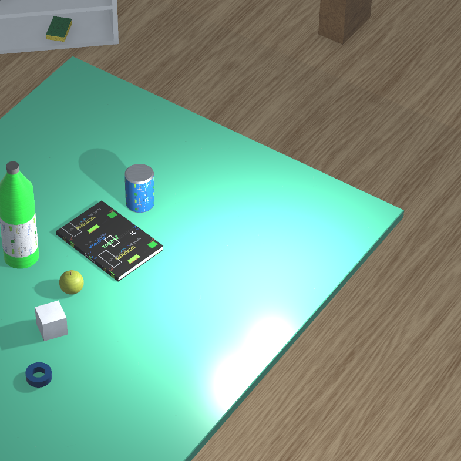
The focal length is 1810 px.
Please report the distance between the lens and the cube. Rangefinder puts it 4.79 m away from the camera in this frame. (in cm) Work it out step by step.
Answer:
Depth ≈ 479.0 cm (from the question)
So the depth is 479.0 cm.
